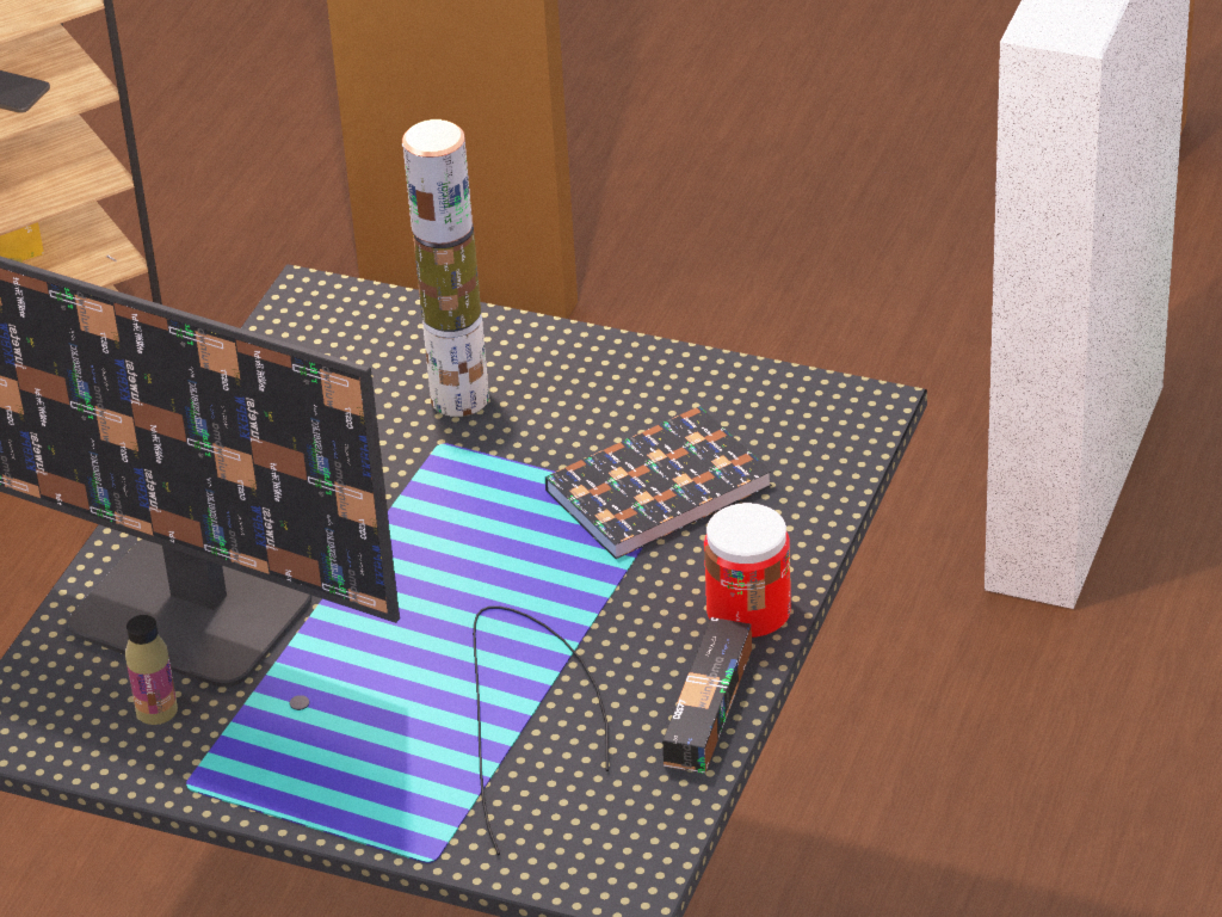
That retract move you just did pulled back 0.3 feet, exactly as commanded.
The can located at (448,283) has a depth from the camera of 12.5 feet.
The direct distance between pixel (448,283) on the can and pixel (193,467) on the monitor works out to 1.3 feet.
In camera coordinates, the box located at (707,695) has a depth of 11.6 feet.
